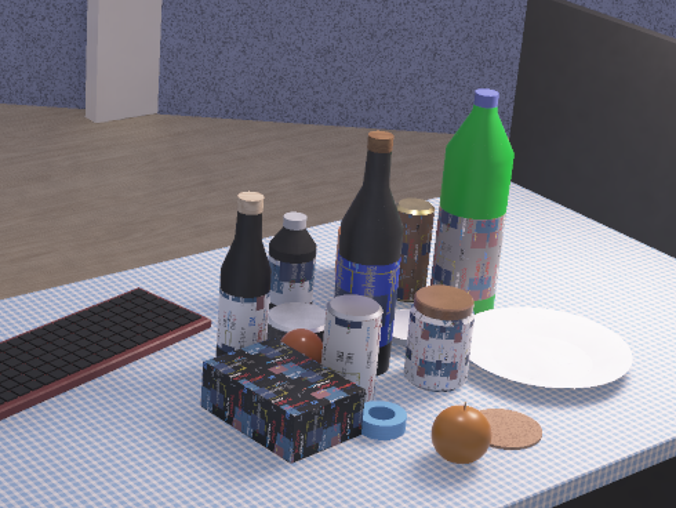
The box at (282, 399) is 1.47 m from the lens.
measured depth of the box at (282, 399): 1.47 m
